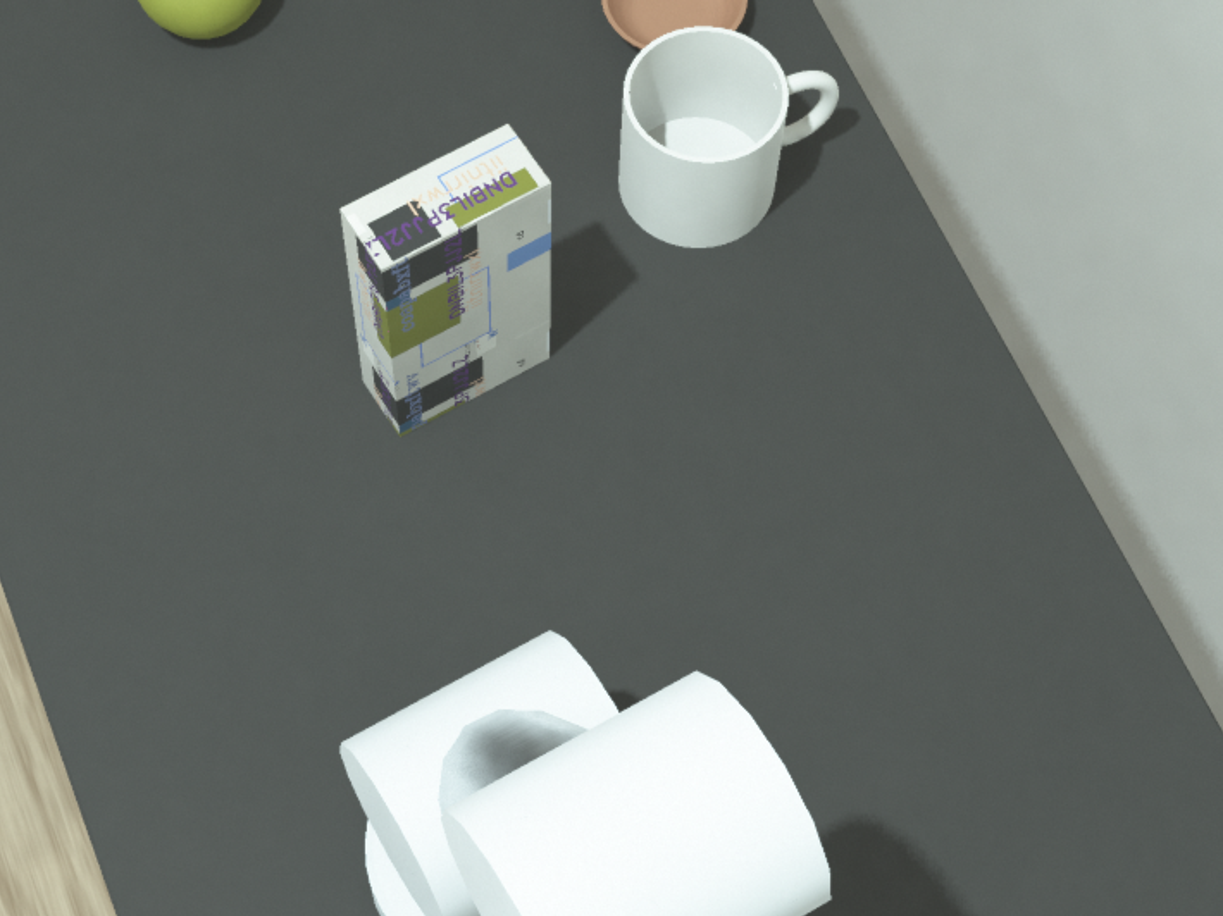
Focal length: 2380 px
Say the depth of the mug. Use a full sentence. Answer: The distance between the lens and the mug is 137.6 cm.
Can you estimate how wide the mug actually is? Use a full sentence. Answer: Width-wise, the mug comes in at 9.6 cm.
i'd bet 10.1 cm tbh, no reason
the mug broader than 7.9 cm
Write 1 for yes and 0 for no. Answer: 1
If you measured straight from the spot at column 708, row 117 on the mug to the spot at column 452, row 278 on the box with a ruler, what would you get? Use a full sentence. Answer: Between the spot at column 708, row 117 on the mug and the spot at column 452, row 278 on the box, the distance is 26.6 cm.
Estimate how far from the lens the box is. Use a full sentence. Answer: The box sits 118.5 cm from the camera.
